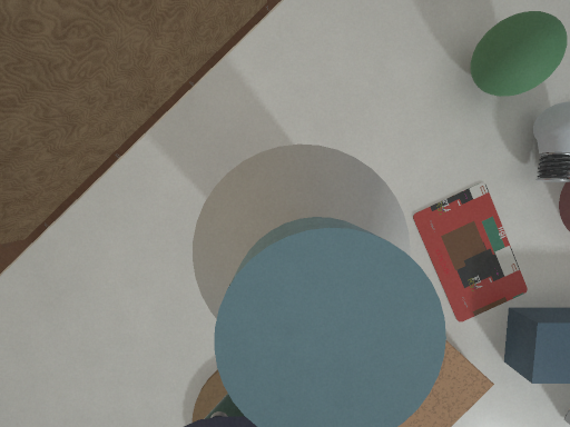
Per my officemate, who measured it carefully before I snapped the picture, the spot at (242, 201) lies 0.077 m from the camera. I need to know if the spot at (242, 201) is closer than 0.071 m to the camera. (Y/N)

N

